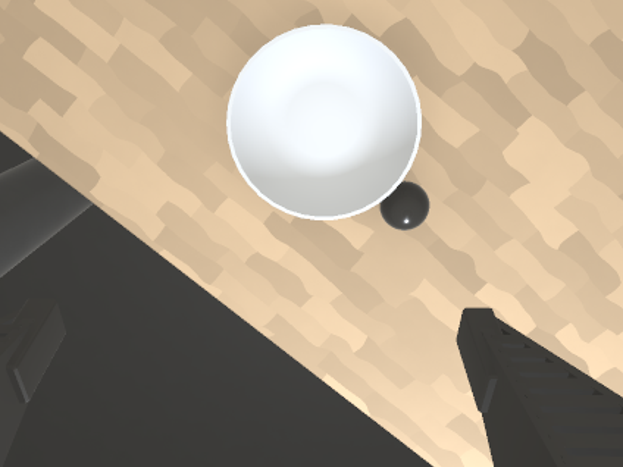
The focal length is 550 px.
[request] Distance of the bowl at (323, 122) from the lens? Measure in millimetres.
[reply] 440 millimetres
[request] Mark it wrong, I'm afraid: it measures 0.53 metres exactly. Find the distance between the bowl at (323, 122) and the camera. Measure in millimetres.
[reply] 530 millimetres
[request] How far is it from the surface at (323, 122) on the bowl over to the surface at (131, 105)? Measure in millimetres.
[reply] 188 millimetres
